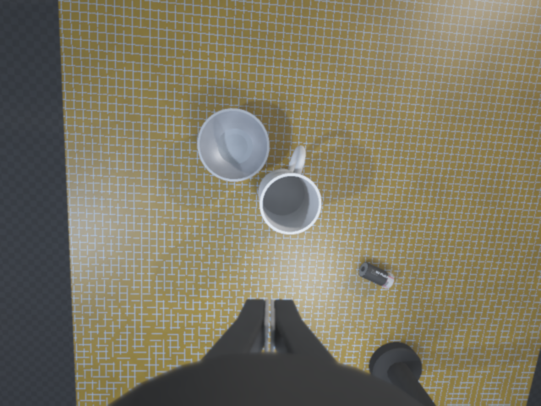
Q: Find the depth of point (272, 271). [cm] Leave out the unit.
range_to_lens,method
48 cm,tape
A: 48
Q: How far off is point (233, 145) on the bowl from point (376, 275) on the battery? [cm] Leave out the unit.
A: 30.6
